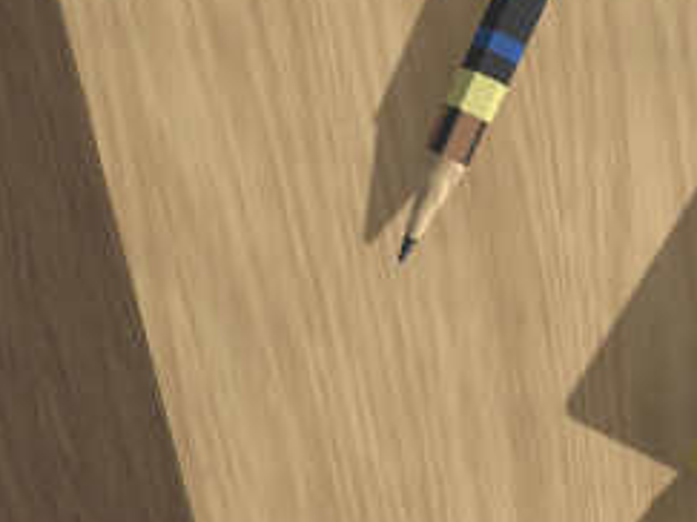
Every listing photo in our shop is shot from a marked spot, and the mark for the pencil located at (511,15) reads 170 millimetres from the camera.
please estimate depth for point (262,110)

roughly 181 millimetres

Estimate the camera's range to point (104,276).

roughly 1016 millimetres

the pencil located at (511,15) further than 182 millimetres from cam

no

